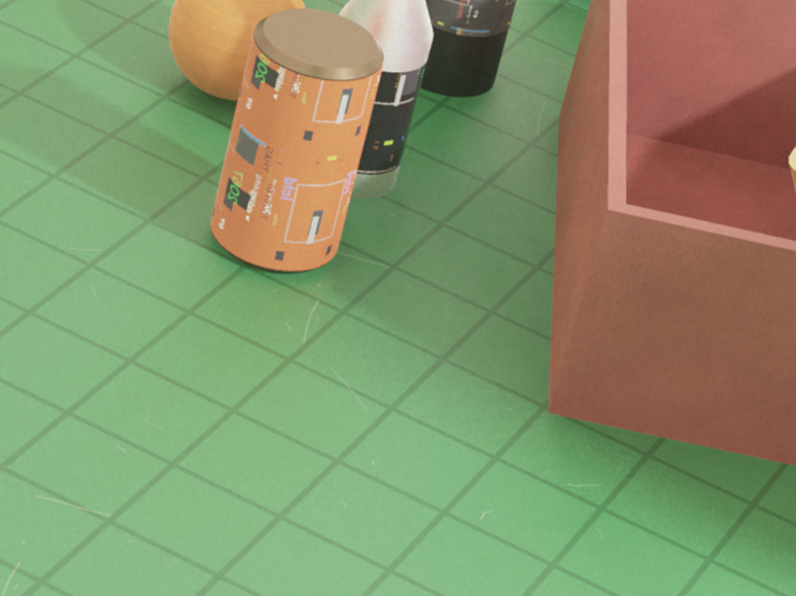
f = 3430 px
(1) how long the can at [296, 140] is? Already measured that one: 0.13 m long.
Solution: 0.13 m
